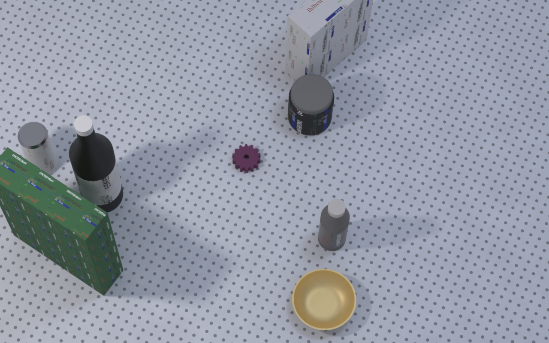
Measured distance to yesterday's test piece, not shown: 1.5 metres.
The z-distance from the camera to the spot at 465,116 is 2.48 metres.
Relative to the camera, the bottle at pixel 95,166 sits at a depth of 2.21 metres.
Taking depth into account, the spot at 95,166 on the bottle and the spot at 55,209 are 0.15 metres apart.
